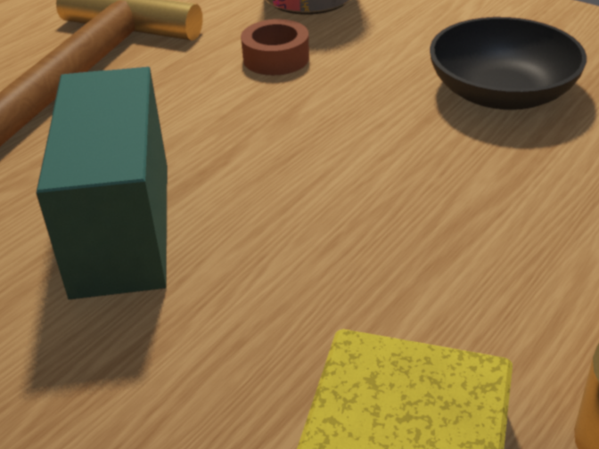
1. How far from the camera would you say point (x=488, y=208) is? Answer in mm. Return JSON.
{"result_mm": 449}
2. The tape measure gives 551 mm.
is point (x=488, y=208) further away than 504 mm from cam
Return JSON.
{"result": true}
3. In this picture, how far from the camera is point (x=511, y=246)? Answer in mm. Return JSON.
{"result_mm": 522}
